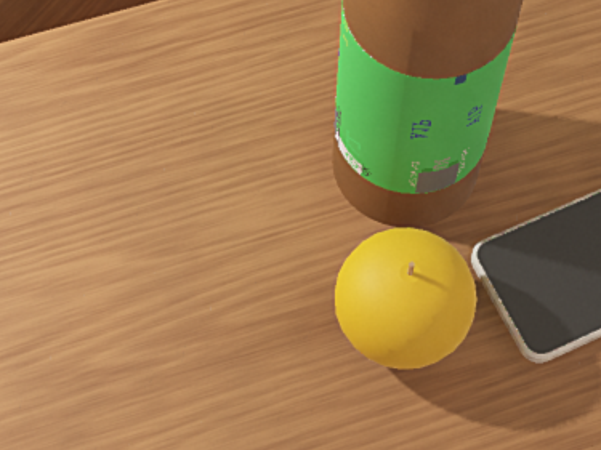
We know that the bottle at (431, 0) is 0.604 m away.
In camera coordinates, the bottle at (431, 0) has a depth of 0.604 m.
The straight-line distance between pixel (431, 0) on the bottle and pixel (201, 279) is 0.226 m.
